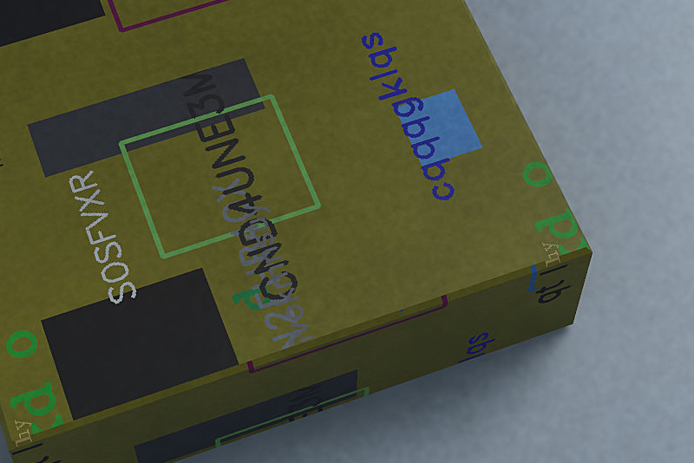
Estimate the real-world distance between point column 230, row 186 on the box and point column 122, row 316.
~2.6 cm

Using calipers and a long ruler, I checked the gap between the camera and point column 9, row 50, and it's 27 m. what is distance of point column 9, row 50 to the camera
About 27.2 cm, going by the photo. Is 27 m a typo?

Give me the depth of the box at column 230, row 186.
Depth: 26.1 cm.

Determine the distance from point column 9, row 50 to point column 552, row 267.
Just about 8.9 cm.

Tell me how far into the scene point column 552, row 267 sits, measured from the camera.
Roughly 25.6 cm from the viewpoint.

